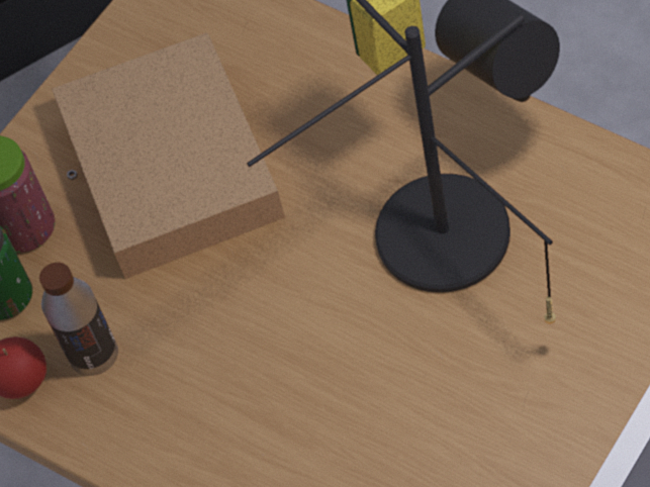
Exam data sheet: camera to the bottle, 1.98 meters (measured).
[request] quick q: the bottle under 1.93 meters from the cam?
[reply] No.
